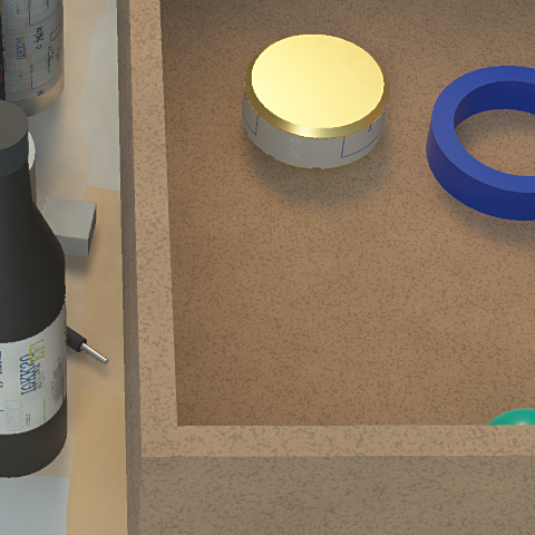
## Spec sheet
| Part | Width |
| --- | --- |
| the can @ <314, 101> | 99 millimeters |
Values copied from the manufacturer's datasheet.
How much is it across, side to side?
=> 99 millimeters
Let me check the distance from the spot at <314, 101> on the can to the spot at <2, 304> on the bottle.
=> approximately 364 millimeters
